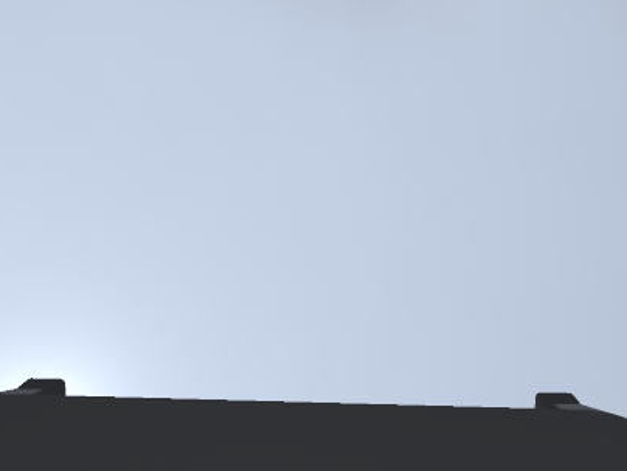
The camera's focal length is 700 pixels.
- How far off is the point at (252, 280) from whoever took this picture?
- Approximately 273 millimetres
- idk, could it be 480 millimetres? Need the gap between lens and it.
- Approximately 273 millimetres
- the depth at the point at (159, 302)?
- Approximately 276 millimetres
